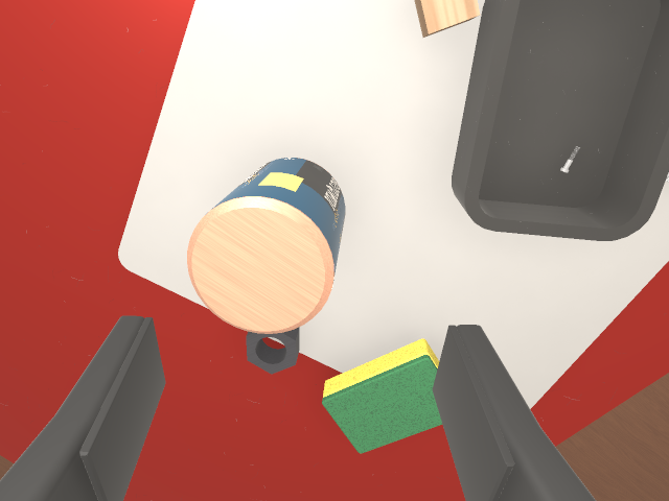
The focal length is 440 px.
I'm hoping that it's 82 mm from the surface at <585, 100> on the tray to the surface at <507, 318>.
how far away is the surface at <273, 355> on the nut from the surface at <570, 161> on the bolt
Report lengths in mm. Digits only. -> 248
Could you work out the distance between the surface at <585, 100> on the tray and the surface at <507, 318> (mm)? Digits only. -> 153
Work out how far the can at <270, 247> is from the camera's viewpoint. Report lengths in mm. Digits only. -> 204
